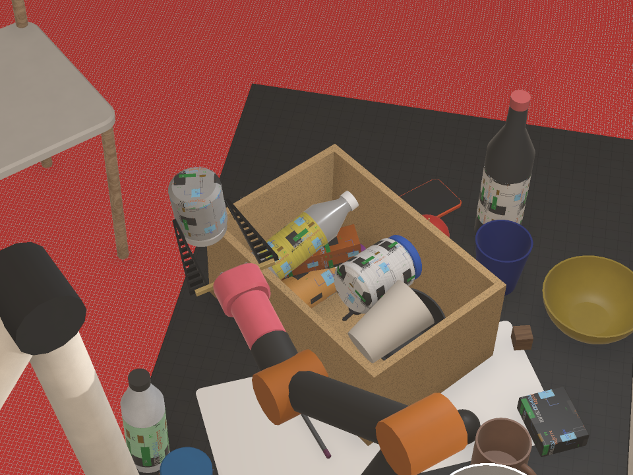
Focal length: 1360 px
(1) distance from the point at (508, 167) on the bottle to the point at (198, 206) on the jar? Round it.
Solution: 2 ft
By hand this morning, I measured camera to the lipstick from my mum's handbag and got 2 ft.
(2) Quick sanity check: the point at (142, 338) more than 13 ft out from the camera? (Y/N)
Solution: N
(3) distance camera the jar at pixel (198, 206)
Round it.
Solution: 6 ft
